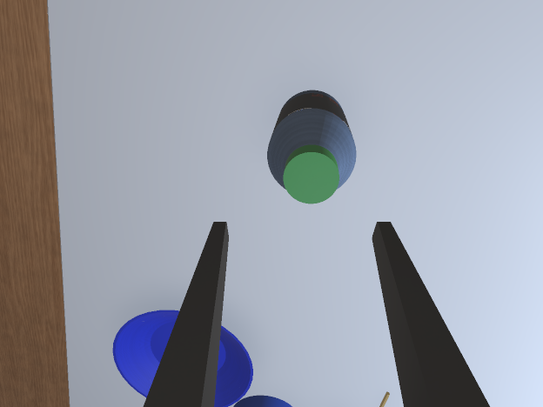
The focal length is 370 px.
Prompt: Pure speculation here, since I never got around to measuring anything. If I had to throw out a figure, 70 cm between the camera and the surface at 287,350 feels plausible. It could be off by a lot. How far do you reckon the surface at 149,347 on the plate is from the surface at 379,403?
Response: 28 cm

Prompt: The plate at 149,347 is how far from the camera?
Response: 43 cm

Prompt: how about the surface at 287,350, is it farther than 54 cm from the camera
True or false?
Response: false

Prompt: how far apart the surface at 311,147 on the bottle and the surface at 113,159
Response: 21 cm

